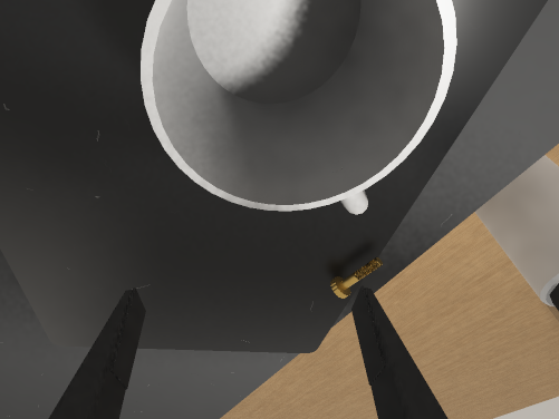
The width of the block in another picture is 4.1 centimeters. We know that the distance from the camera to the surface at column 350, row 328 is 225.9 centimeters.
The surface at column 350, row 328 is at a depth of 225.9 centimeters.
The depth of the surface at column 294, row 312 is 34 centimeters.
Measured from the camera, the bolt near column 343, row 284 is 29.1 centimeters away.
